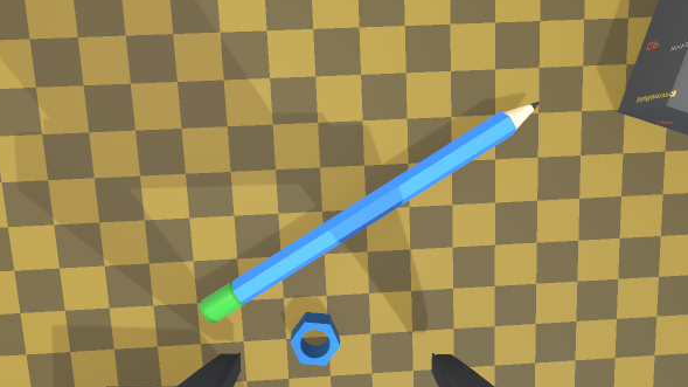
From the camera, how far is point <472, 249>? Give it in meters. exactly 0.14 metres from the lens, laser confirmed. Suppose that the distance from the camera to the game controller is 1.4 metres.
0.14
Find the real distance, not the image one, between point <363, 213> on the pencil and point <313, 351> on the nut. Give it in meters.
0.058
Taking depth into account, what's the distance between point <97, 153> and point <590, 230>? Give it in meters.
0.19
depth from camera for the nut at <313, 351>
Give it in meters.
0.137
